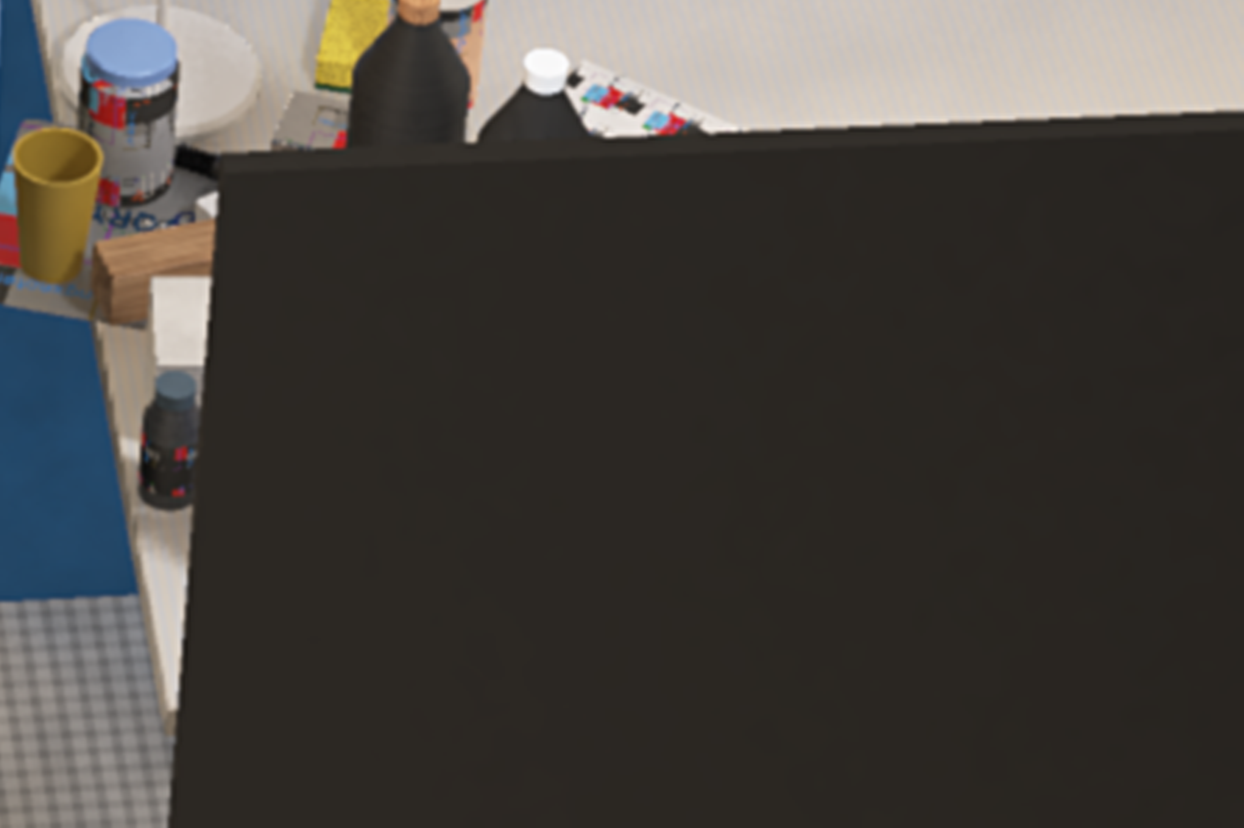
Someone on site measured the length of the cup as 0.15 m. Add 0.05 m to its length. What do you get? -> 0.2 m
